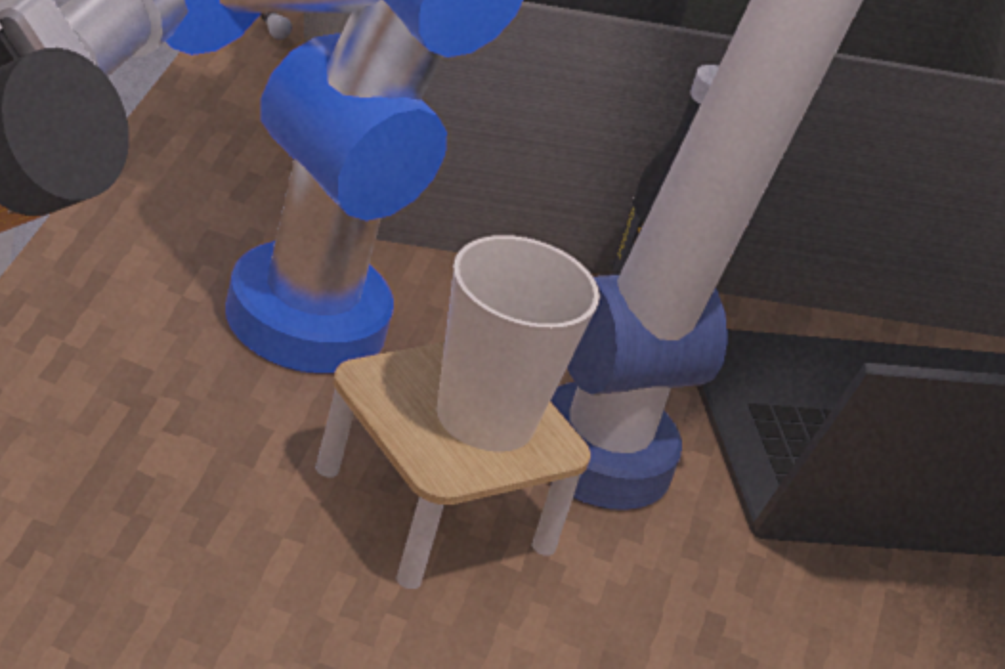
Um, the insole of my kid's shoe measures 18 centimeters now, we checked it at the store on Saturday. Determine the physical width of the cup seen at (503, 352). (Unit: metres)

I'd say 0.08 m.

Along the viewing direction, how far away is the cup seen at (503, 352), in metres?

1.55 m or so.

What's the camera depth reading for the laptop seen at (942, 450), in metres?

I'd say 1.63 m.

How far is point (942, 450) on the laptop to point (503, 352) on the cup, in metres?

0.31 m or so.

